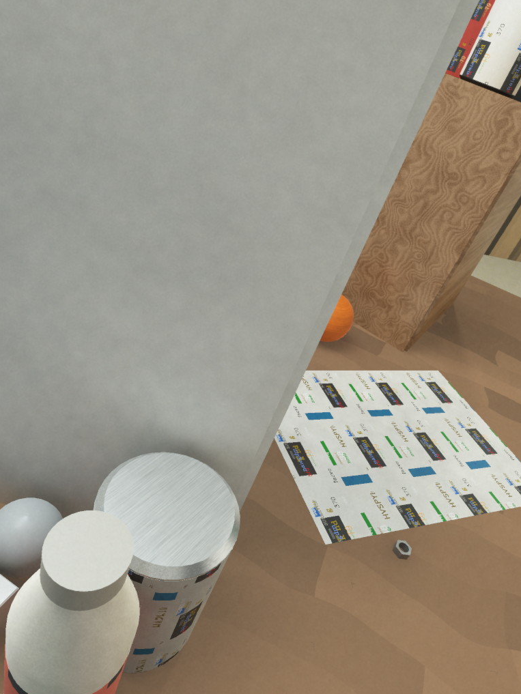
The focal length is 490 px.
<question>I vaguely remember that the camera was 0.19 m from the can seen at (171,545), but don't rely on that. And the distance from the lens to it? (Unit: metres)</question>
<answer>0.229</answer>
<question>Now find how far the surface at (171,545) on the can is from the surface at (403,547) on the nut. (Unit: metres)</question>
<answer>0.252</answer>
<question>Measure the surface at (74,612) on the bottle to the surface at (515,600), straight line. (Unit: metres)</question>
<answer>0.38</answer>
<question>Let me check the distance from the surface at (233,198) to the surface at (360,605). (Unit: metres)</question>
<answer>0.305</answer>
